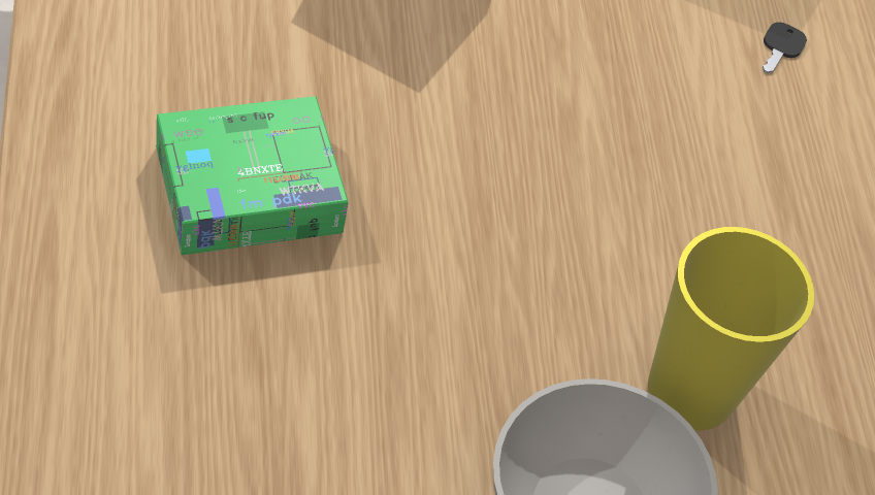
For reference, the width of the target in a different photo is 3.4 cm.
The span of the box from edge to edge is 9 cm.
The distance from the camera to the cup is 86.3 cm.
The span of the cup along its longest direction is 10.3 cm.
